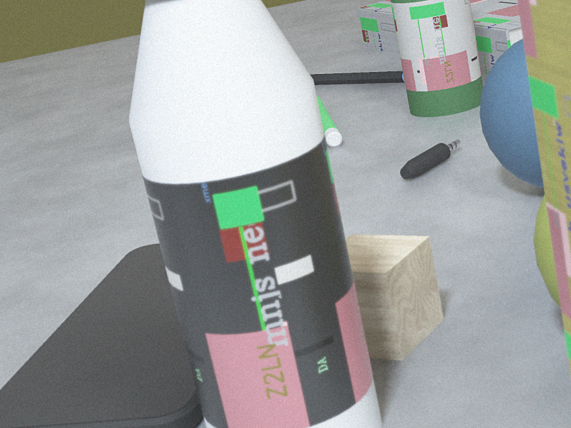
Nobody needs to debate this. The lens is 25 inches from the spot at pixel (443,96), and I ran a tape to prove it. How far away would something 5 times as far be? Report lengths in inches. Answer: 125 inches
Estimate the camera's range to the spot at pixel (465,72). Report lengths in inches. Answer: around 24.9 inches
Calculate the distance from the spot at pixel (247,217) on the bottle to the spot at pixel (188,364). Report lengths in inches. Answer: around 4.1 inches
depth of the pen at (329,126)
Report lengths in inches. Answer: around 24.9 inches
